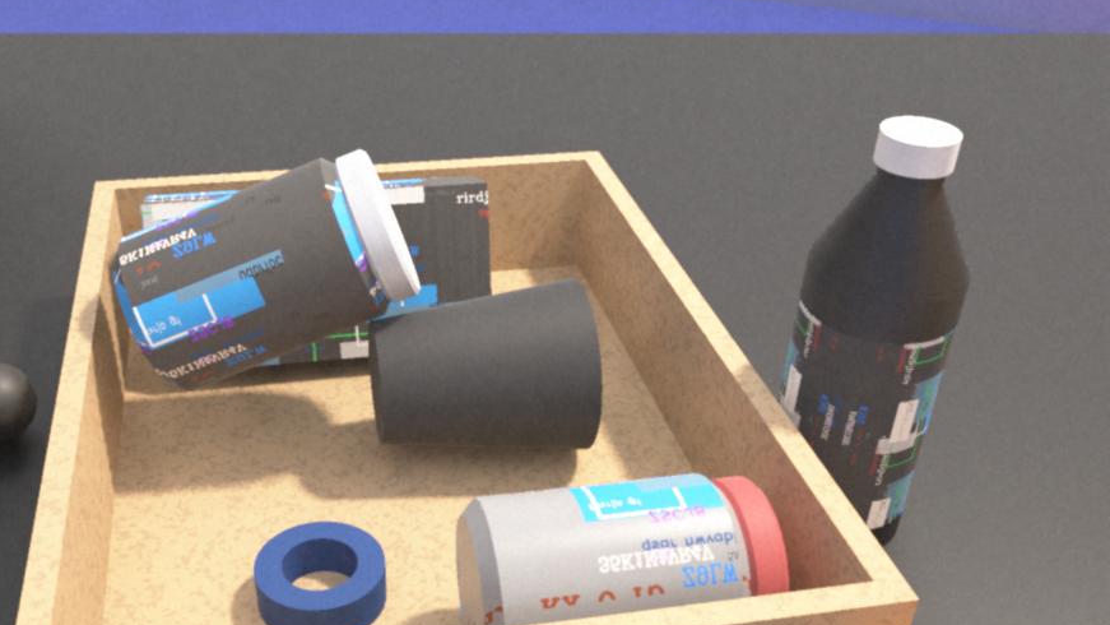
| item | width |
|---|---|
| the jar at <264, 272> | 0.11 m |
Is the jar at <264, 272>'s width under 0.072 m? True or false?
false

